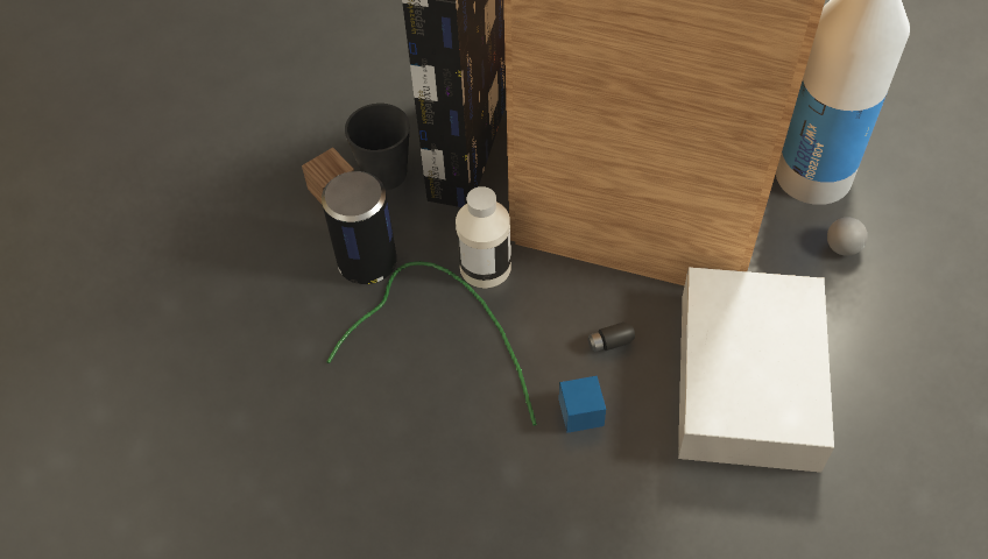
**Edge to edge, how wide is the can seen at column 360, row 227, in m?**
0.064 m, roughly.

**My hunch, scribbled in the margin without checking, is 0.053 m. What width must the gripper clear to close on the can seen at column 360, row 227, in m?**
Approximately 0.064 m.

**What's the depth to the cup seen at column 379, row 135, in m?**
Looks like 1.281 m.

